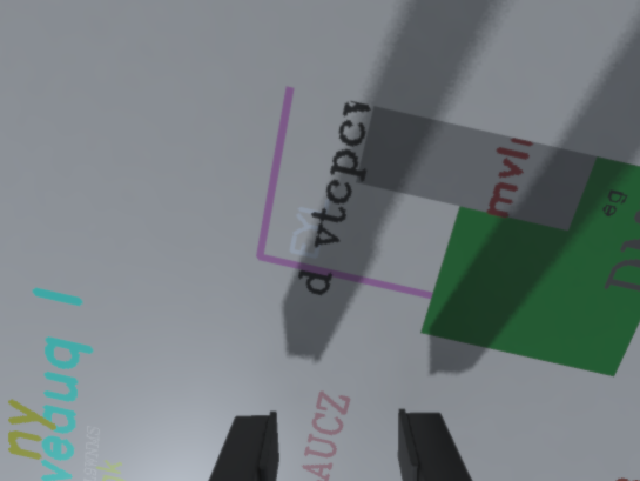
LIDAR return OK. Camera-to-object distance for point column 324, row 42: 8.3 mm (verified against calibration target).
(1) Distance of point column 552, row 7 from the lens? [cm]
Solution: About 7.8 cm.
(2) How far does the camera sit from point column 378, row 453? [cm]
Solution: About 11 cm.
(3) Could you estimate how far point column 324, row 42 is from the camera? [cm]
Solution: Roughly 8.3 cm. The 8.3 mm figure must have the wrong number or unit.
